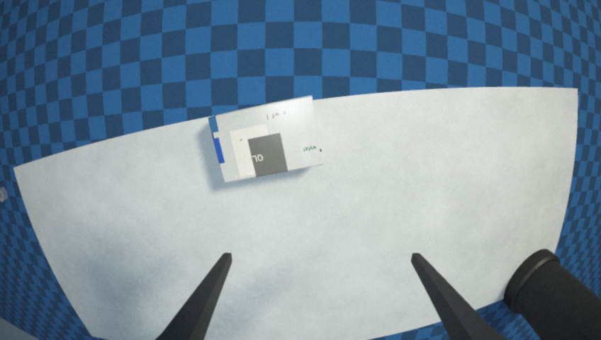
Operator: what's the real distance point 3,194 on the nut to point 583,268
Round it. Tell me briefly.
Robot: ~33 inches
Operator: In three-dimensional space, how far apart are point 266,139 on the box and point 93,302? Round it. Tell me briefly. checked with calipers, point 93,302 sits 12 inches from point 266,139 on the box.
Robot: Straight line: 12 inches.
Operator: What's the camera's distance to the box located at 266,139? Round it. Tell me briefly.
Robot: It's 7 inches away.
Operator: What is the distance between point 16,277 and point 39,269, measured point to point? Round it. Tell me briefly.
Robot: 4 inches
